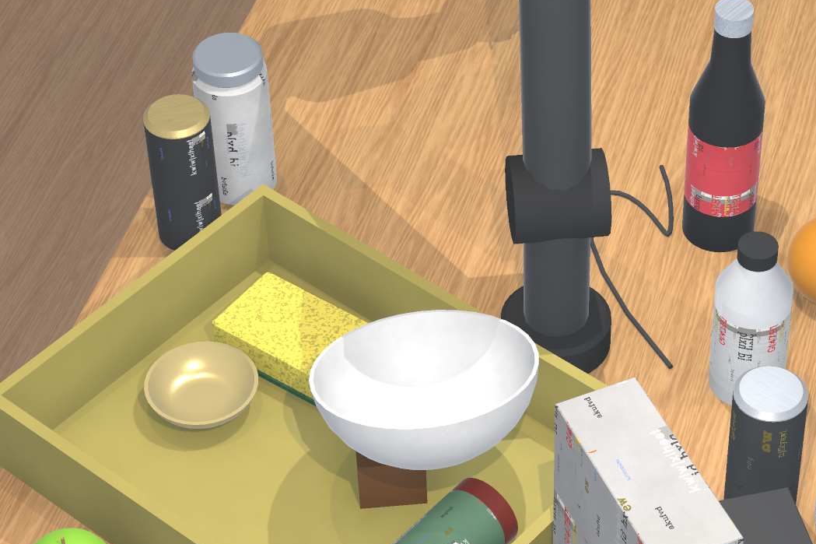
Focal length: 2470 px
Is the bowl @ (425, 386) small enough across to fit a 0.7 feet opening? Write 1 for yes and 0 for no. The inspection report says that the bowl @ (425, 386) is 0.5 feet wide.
1
